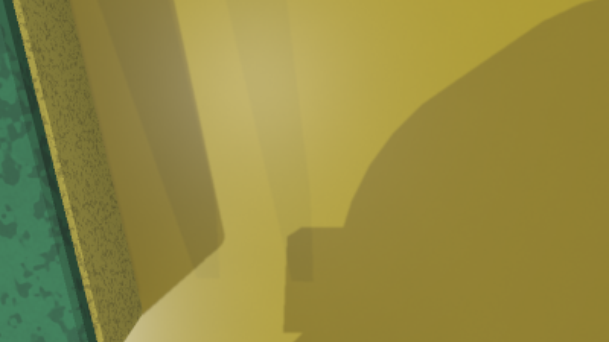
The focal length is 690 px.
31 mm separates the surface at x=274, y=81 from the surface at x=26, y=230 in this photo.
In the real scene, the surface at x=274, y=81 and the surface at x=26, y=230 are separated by 31 mm, point to point.
